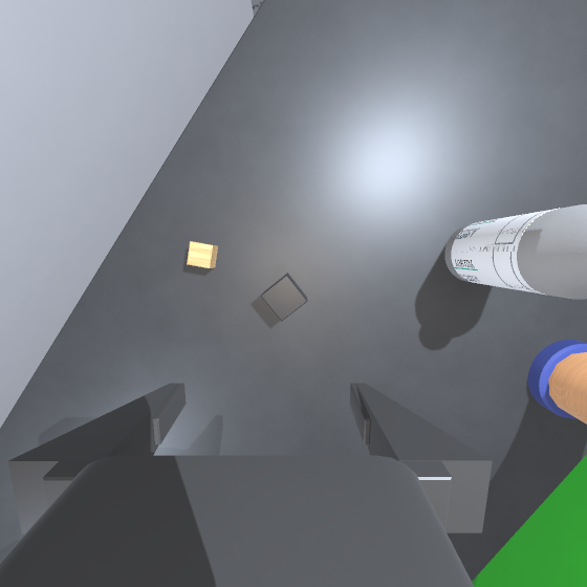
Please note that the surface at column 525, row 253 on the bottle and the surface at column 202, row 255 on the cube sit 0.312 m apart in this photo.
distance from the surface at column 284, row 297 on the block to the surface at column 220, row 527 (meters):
0.299
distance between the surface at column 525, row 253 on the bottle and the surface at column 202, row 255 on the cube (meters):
0.312
